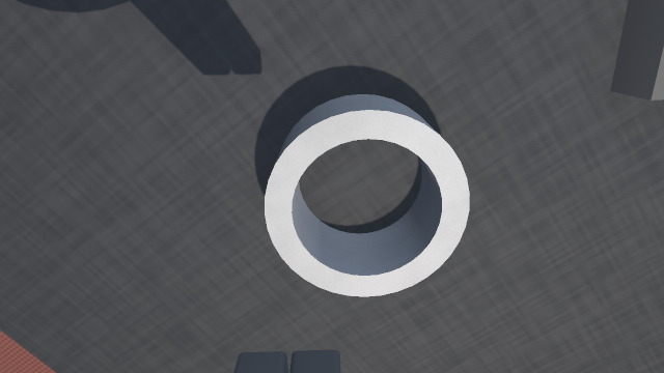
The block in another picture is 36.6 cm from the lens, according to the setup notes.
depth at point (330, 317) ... 28.6 cm
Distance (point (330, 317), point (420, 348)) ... 7.3 cm
